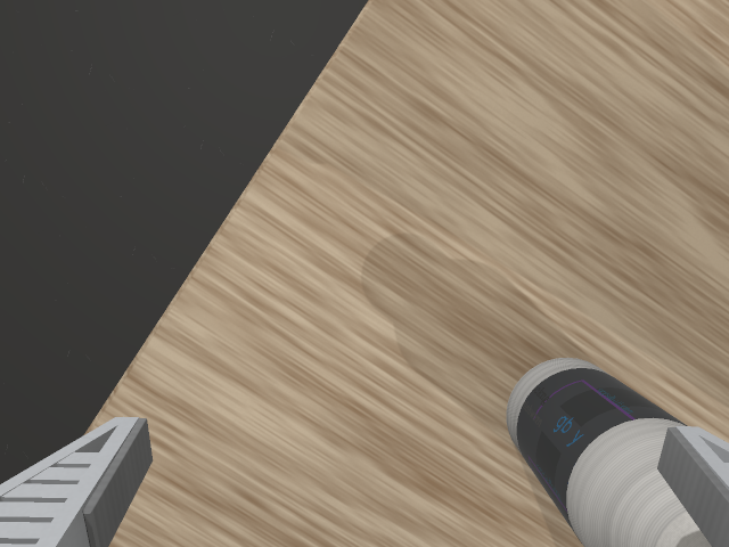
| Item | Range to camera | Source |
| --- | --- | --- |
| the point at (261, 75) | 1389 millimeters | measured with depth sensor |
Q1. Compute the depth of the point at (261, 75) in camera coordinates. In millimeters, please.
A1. The range from the camera to the point at (261, 75) is 1389 millimeters.

